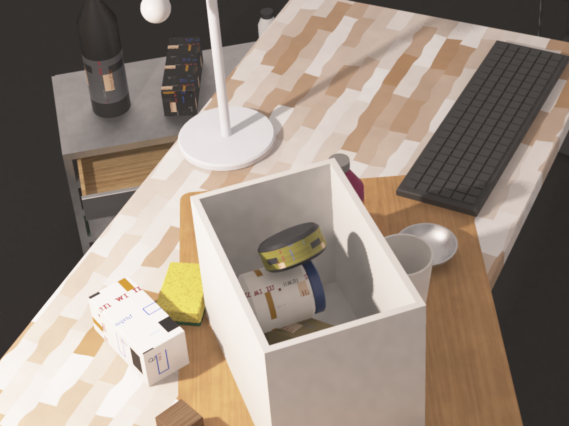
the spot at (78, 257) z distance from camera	3.38 m
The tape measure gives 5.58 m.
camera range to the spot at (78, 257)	5.58 m
